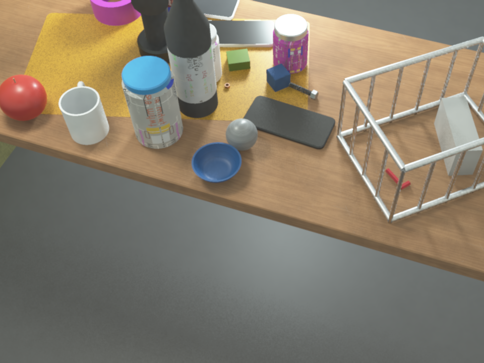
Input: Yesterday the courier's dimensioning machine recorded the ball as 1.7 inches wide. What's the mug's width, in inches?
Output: 2.1 inches
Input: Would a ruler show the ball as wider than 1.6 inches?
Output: yes
